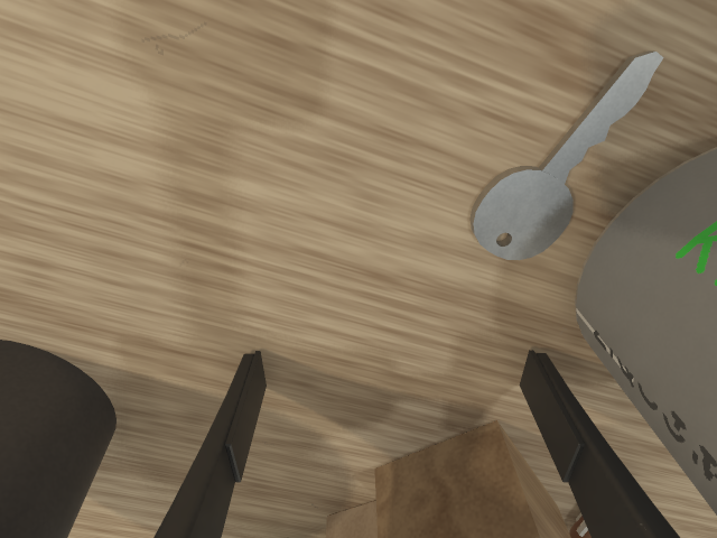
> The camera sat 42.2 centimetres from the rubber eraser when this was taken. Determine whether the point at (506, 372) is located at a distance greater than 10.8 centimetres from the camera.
yes
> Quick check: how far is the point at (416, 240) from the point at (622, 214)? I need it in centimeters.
5 centimetres
